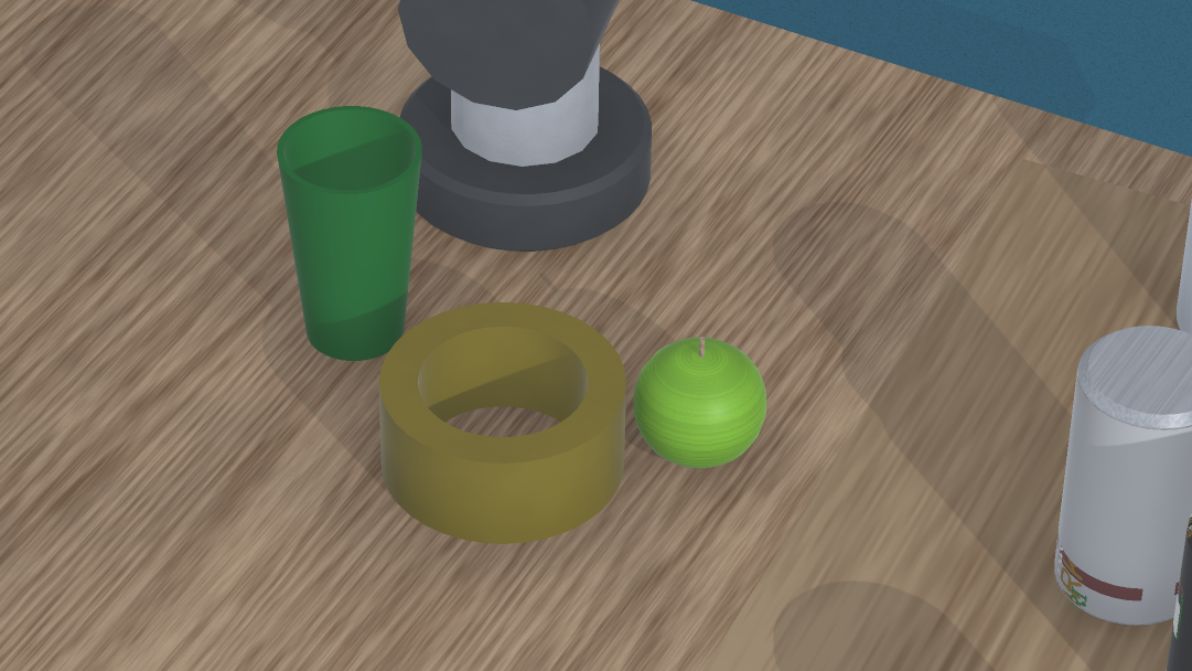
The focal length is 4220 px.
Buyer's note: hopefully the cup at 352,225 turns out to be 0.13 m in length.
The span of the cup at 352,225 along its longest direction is 0.12 m.
